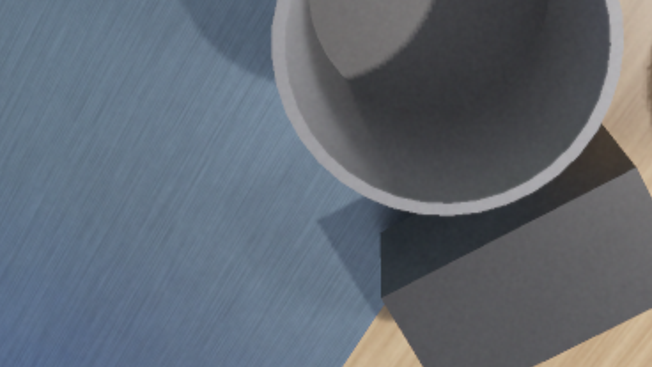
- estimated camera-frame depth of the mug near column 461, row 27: 32.3 cm.
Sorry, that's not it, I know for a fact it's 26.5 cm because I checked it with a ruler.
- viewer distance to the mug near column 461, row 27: 26.5 cm.
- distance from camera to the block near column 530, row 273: 24.2 cm.
